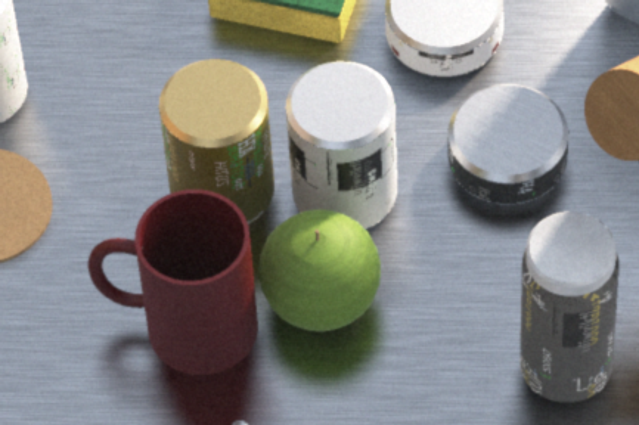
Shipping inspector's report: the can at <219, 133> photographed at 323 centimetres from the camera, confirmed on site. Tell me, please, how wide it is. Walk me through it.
Depth: about 323.0 cm, as given
Endpoints: (164, 147), (271, 137)
Size in the image = sqrt((271 - 164)^2 + (147 - 137)^2) = 107 px
Focal length: about 3520 px
Real size = depth * size in the image / focal length = 323.0 * 107 / 3520 = 9.8 cm
